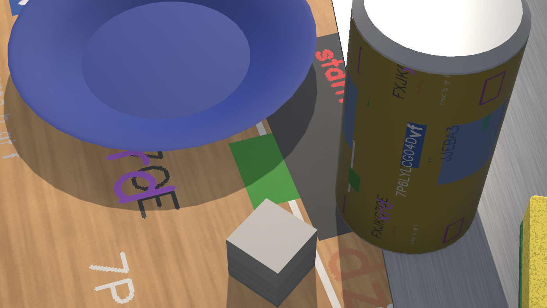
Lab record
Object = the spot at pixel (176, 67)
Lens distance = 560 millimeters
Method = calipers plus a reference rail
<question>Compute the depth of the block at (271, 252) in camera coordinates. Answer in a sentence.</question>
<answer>The camera is separated from the block at (271, 252) by 437 millimeters.</answer>
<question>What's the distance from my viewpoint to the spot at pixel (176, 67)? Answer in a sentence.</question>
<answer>In camera coordinates, the spot at pixel (176, 67) has a depth of 560 millimeters.</answer>
